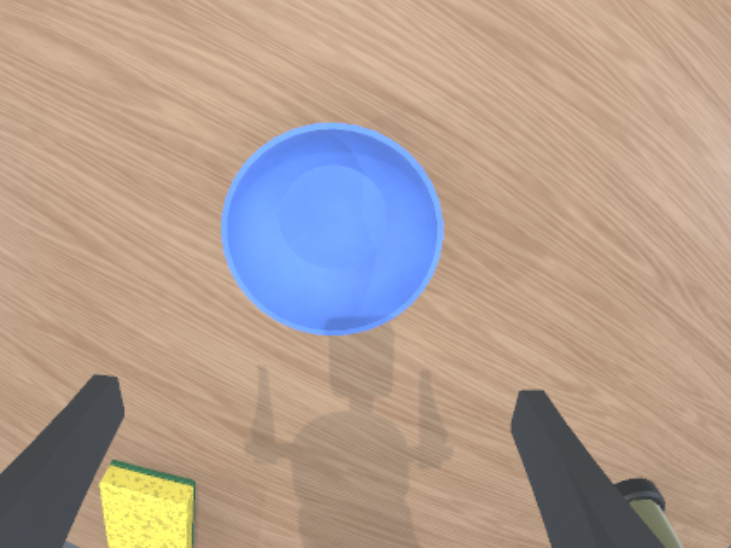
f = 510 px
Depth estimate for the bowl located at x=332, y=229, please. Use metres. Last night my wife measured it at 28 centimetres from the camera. 0.28 m.
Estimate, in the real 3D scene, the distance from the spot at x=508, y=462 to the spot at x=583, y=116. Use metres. It comes to 0.248 m.
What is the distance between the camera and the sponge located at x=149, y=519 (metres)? The depth is 0.33 m.
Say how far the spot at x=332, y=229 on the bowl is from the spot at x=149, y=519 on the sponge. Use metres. 0.261 m
